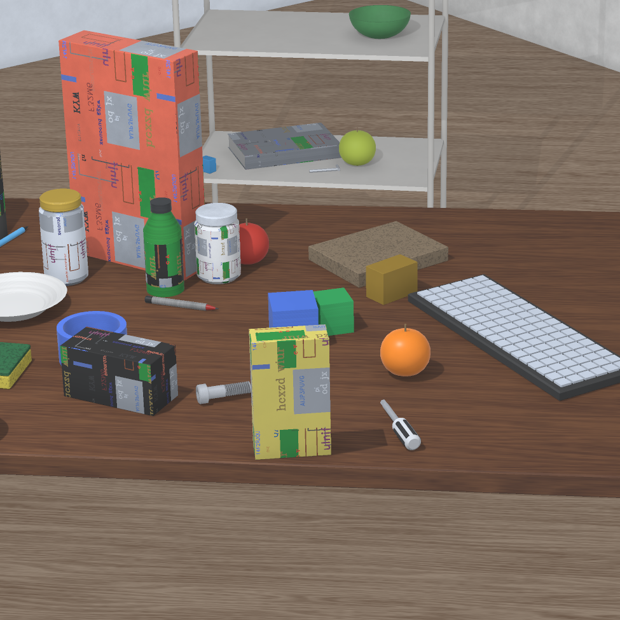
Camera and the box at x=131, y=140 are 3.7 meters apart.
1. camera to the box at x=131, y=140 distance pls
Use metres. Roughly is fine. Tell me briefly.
Using the given value, 3.7 meters.
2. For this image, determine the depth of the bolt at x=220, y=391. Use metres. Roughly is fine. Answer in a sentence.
That's 3.3 meters.
